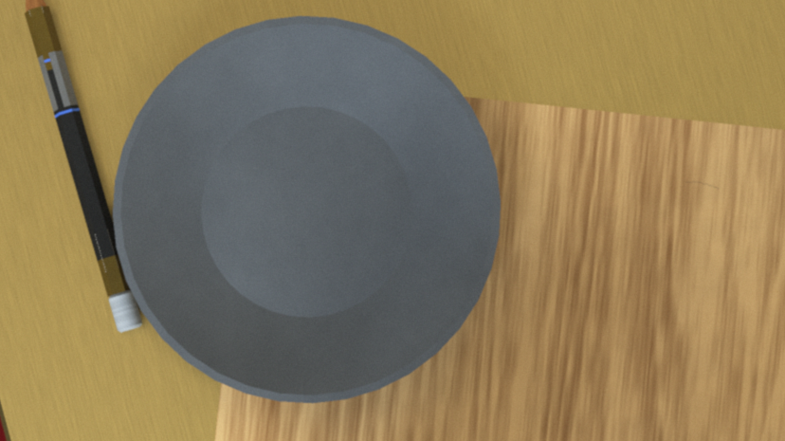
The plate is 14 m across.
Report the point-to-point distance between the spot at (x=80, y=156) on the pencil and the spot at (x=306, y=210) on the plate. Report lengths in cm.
9 cm
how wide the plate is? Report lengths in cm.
About 14 cm, going by the photo. Is 14 m a typo?
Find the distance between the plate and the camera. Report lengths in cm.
75 cm
